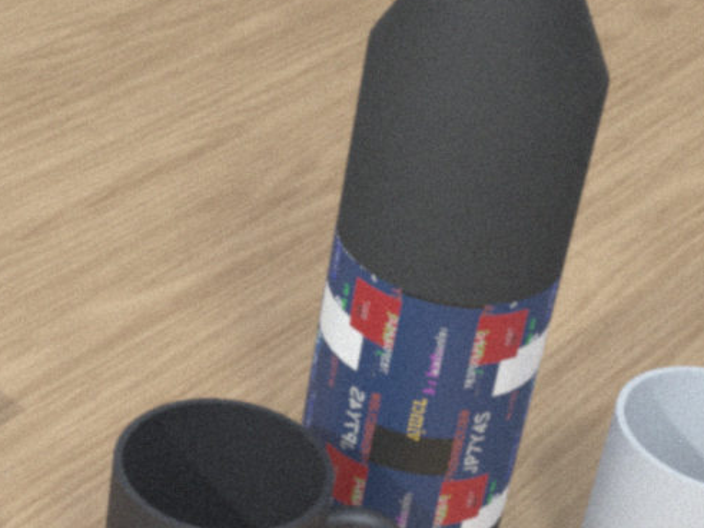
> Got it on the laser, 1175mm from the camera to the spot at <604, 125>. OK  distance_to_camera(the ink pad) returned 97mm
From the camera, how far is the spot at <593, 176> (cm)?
111.4 cm
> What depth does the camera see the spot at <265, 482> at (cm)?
71 cm
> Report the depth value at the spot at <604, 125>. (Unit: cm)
117.5 cm
